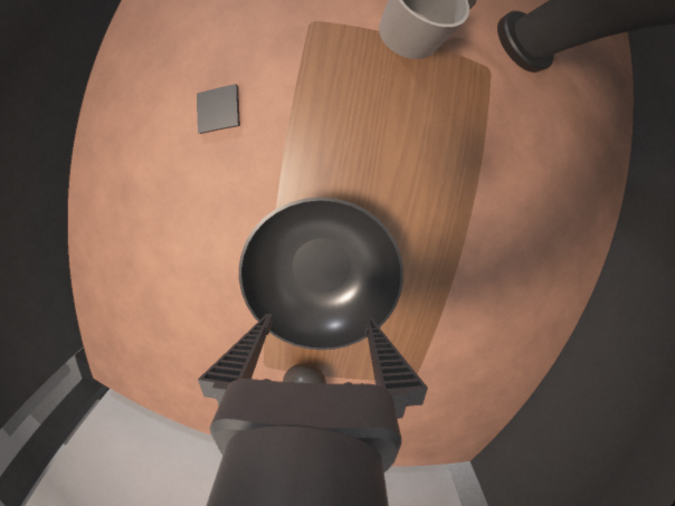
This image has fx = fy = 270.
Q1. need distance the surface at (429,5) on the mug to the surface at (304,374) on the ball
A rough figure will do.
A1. The 3D distance between the surface at (429,5) on the mug and the surface at (304,374) on the ball comes to 18 inches.

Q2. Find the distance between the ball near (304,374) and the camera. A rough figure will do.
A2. The camera sees the ball near (304,374) at a depth of 12 inches.

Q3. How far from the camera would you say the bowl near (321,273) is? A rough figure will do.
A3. The scene depth at the bowl near (321,273) is 12 inches.

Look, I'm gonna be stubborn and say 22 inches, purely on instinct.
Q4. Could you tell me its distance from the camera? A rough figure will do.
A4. Measured from the camera, the bowl near (321,273) is 12 inches away.

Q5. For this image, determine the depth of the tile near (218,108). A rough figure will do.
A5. The camera is separated from the tile near (218,108) by 9 inches.

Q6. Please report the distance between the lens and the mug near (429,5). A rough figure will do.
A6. The mug near (429,5) sits 7 inches from the camera.

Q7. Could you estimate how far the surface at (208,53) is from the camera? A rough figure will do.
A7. The distance from the camera to the surface at (208,53) is 9 inches.

